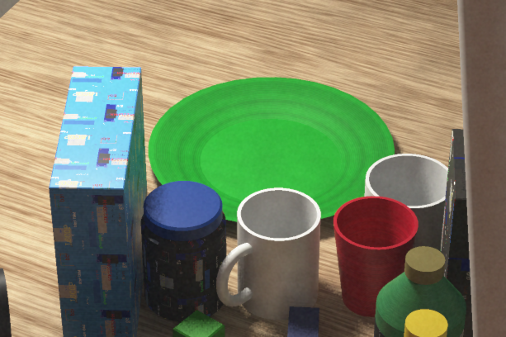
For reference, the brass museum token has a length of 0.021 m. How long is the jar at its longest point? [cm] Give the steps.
Distance ≈ 140.2 cm
Endpoints: (183, 181), (183, 320)
Apparent size = 320 − 181 = 139 px
Focal length ≈ 1620 px
Real size = distance × apparent size / focal length = 140.2 × 139 / 1620 = 12.0 cm
